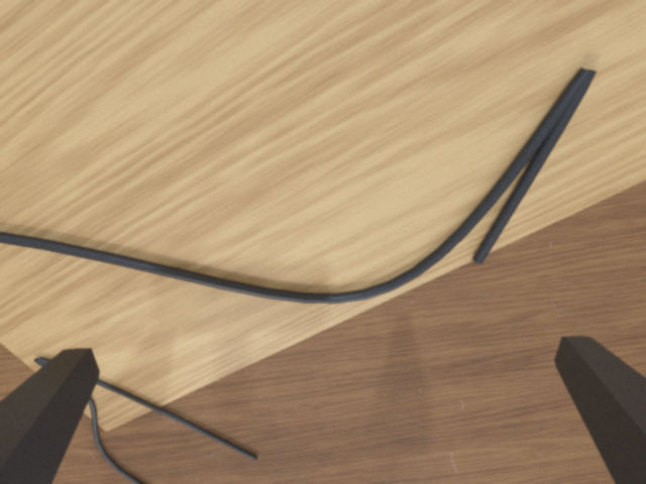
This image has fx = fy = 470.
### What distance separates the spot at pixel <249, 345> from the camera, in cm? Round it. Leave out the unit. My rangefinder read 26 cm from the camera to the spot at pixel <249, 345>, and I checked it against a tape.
26

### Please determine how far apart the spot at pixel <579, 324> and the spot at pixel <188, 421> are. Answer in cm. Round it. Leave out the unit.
23

